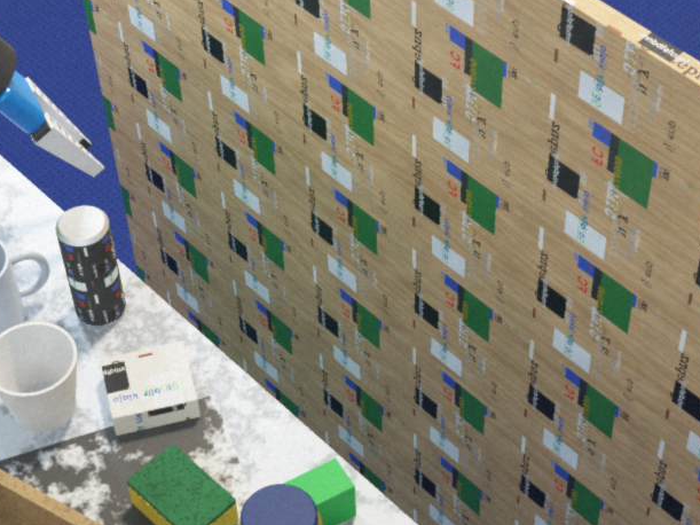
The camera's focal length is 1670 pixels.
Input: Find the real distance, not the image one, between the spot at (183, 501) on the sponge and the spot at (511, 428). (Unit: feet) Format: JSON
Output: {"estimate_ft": 1.5}
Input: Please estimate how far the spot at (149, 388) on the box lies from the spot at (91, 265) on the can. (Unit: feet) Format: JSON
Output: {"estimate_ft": 0.4}
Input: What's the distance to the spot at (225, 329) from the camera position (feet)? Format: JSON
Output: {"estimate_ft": 7.6}
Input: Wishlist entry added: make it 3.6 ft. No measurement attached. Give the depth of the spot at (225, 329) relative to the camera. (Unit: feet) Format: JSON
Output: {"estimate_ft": 7.6}
